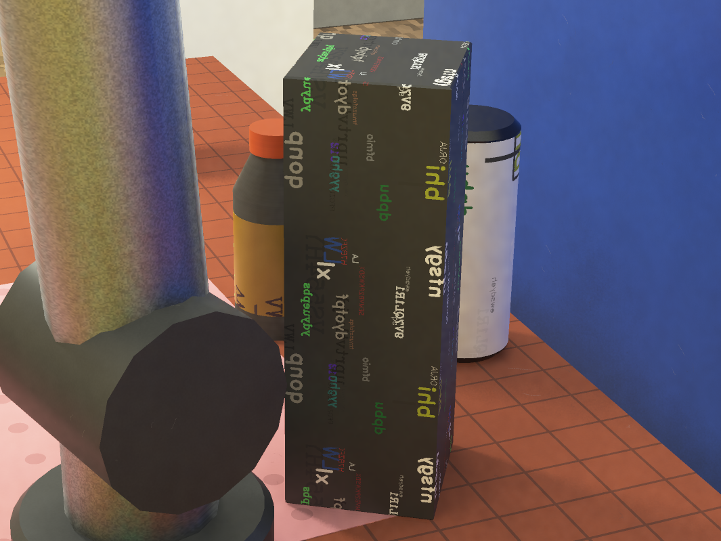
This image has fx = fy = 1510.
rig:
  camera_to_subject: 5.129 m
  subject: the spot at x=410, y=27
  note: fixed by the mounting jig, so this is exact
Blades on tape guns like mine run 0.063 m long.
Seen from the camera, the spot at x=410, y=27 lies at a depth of 5.129 m.
